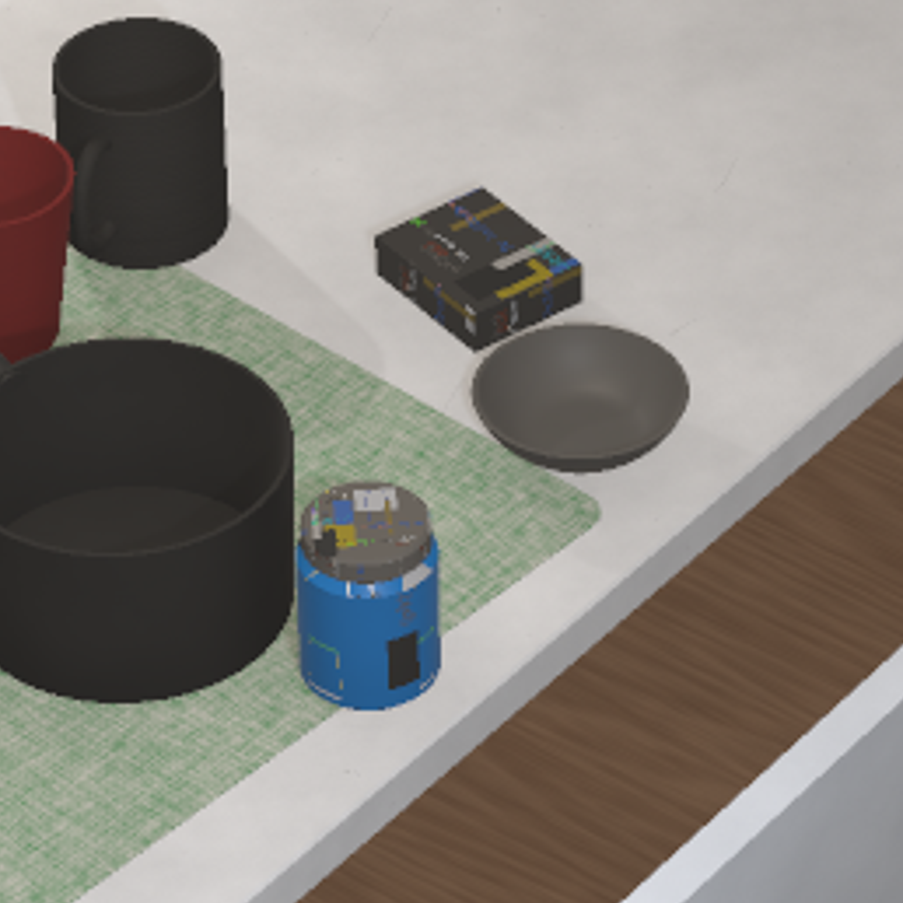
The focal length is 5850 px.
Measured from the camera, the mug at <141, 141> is 305 cm away.
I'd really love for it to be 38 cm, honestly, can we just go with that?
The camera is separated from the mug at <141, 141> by 305 cm.
